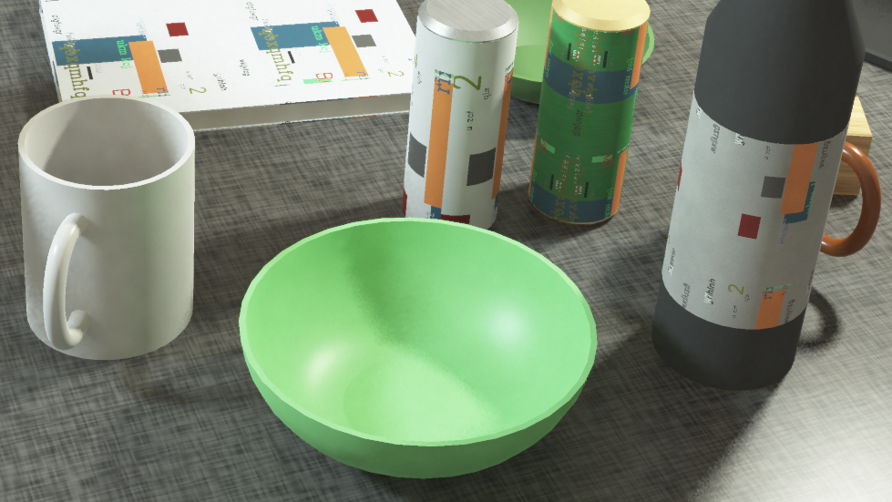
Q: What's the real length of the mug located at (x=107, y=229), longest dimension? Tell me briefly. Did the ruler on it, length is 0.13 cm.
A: It looks closer to 0.13 m, so I'd double-check that 0.13 cm.
